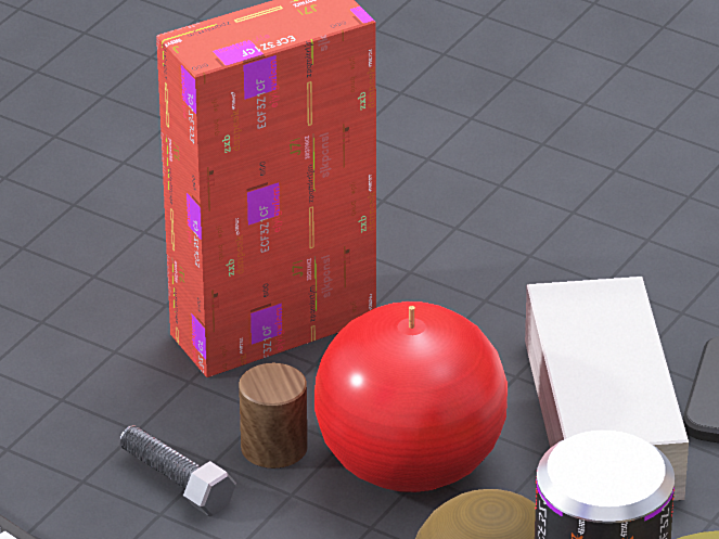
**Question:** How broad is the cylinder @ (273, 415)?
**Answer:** 0.03 meters

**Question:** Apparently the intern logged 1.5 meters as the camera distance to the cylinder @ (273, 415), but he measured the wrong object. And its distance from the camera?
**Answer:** 1.61 meters

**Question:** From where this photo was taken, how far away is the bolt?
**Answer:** 1.59 meters

